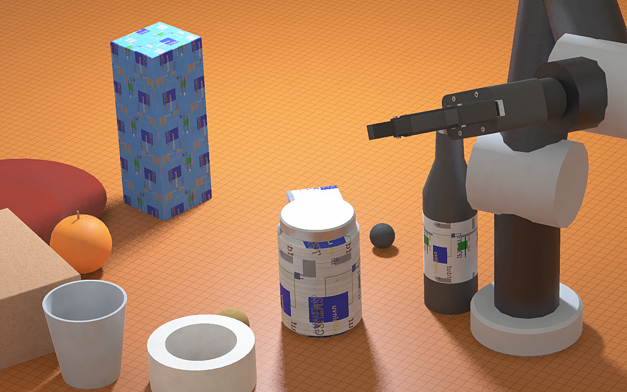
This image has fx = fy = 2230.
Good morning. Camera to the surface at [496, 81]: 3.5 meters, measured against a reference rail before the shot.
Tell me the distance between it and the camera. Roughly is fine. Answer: 3.5 meters
